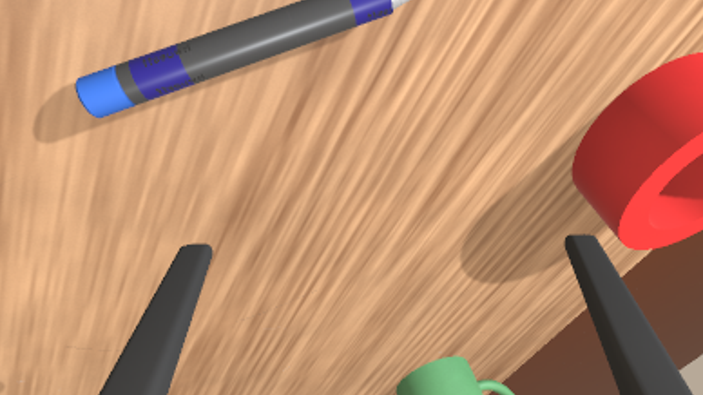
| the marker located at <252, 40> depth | 17 cm. |
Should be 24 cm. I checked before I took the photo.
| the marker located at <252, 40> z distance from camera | 24 cm. |
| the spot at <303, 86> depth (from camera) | 29 cm. |
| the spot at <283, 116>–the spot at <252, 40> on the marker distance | 7 cm. |
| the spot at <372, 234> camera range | 41 cm. |
